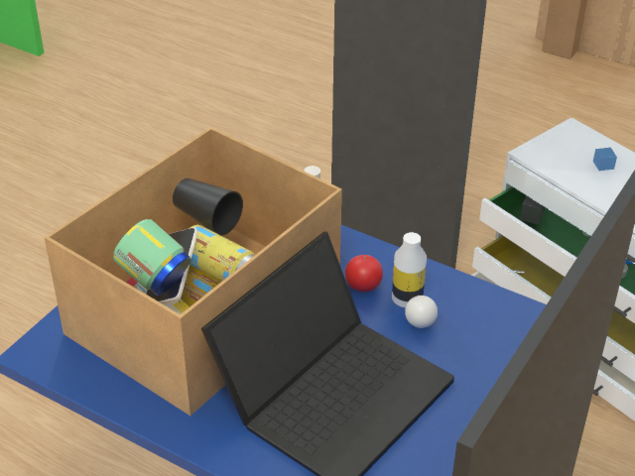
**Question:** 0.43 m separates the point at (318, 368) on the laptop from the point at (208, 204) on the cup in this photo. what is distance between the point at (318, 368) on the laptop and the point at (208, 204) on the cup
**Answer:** 0.43 m

